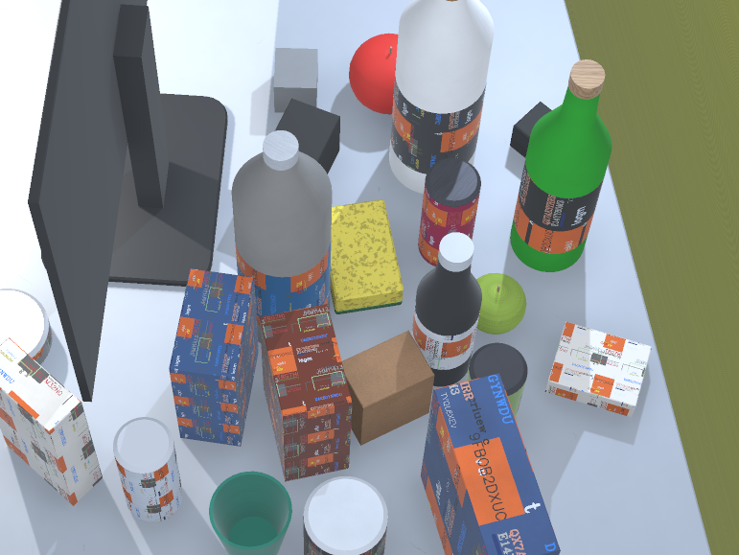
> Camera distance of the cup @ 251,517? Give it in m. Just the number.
1.71
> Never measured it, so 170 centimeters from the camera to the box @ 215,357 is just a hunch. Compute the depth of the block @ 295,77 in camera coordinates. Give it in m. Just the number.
1.88
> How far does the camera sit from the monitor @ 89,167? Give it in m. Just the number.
1.53
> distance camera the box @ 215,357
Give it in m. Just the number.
1.61
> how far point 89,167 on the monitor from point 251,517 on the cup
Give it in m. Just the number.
0.38
